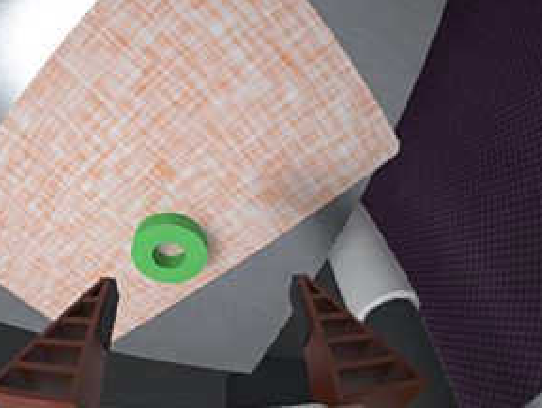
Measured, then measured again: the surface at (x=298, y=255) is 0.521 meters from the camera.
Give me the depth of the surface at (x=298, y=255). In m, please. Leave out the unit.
0.521

